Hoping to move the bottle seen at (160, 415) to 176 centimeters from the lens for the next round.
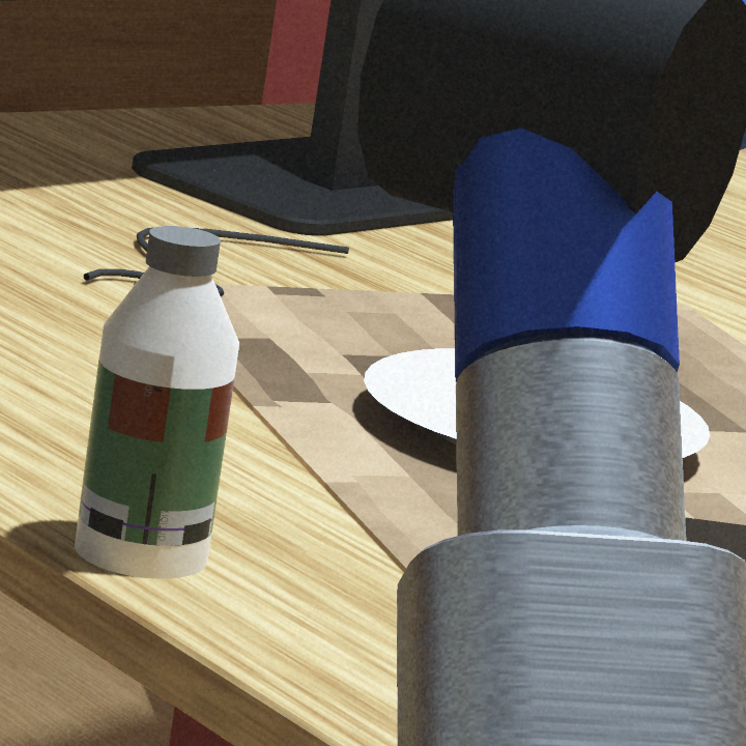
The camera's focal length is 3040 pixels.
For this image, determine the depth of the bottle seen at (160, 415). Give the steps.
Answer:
Real size ≈ 5.7 cm
Edges: (95, 392), (229, 411)
Apparent size = √((229 - 95)² + (411 - 392)²) = 135 px
Depth = focal length · real size / apparent size = 3040 · 5.7 / 135 = 128.4 cm
